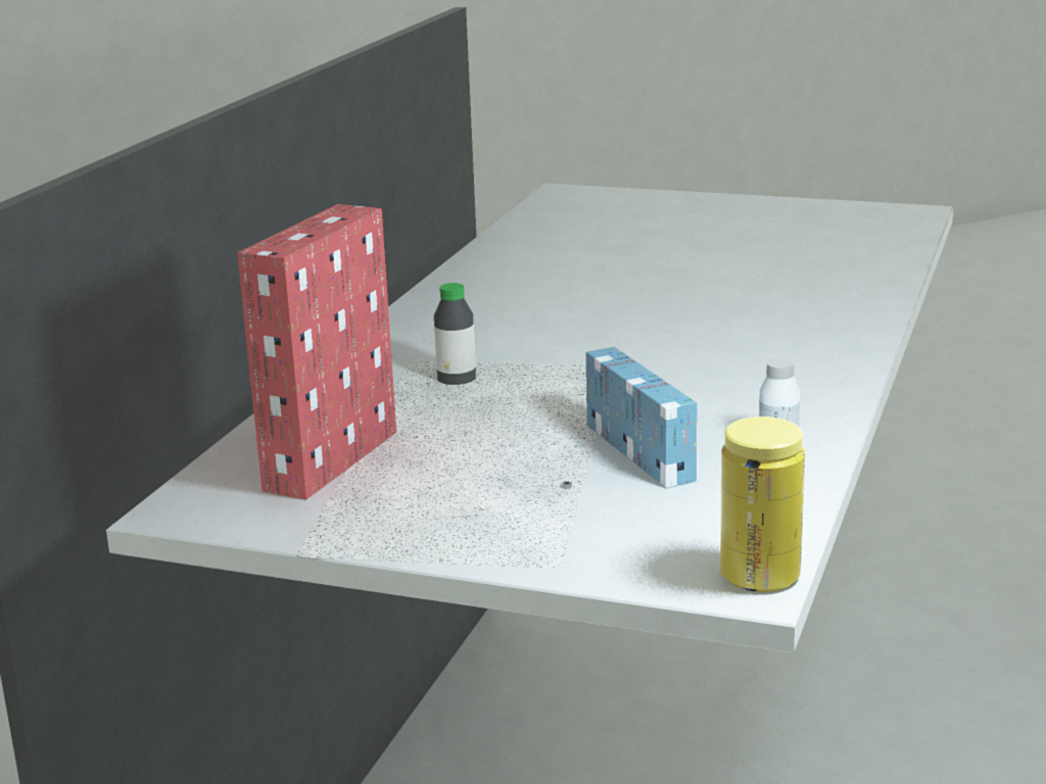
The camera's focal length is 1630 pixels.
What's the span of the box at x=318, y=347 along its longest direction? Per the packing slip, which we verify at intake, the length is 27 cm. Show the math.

Physical size = 27.0 cm (from the question)
Answer: 27.0 cm
